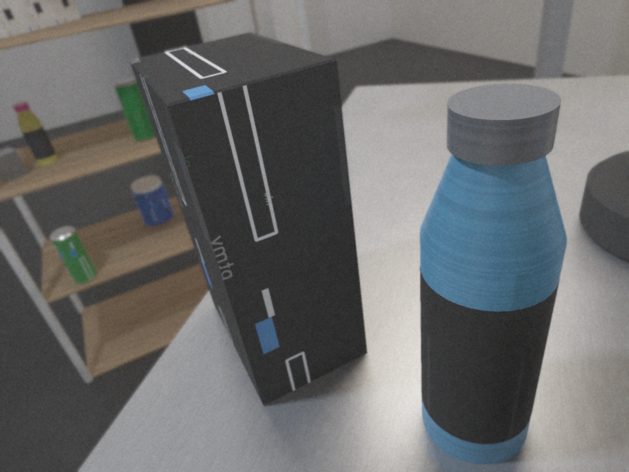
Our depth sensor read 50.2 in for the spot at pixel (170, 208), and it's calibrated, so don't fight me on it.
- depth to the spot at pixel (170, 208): 50.2 in.
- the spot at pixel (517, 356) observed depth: 6.2 in.
